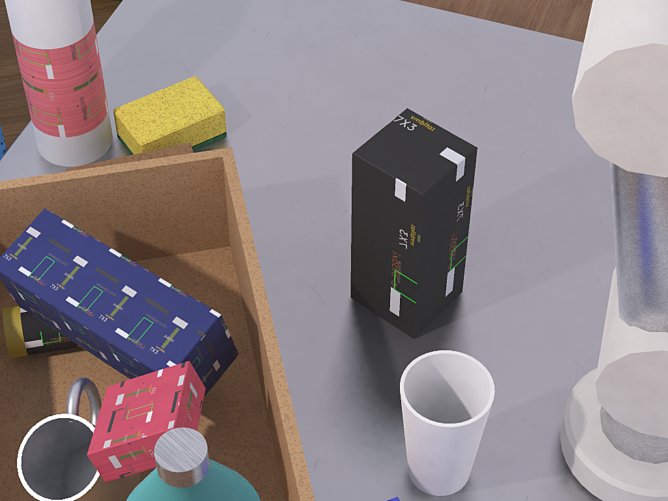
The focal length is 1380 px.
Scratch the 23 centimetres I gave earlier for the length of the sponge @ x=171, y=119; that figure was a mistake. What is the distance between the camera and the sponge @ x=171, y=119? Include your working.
Real size: about 10.5 cm
Endpoints: (122, 142), (219, 103)
Size in the image = sqrt((219 - 122)^2 + (142 - 103)^2) = 105 px
Distance = focal length * real size / size in the image = 1380 * 10.5 / 105 = 138.0 cm
